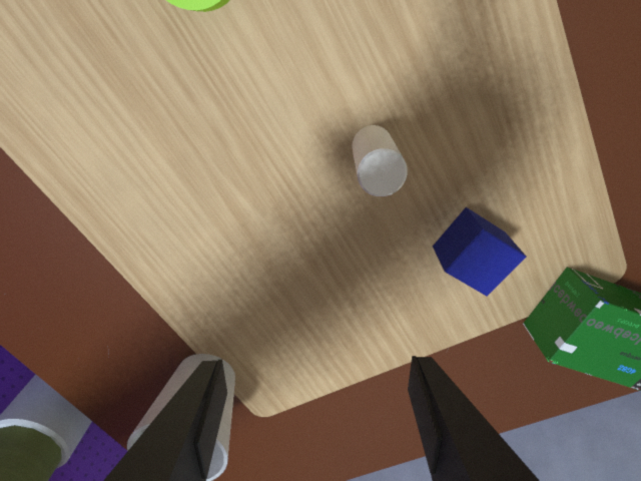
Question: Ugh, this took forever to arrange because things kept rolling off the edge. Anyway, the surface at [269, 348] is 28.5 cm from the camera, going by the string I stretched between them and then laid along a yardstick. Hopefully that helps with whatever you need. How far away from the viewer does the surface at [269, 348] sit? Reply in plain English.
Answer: The depth is 28.5 cm.

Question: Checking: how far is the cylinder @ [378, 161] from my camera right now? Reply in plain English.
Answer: The depth is 16.8 cm.

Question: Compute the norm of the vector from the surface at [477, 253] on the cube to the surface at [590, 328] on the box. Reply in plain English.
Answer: 8.4 cm

